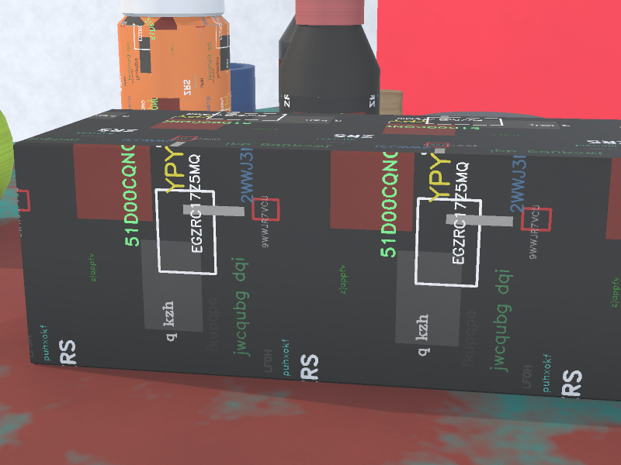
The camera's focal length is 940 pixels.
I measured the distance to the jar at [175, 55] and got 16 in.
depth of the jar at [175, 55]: 16 in
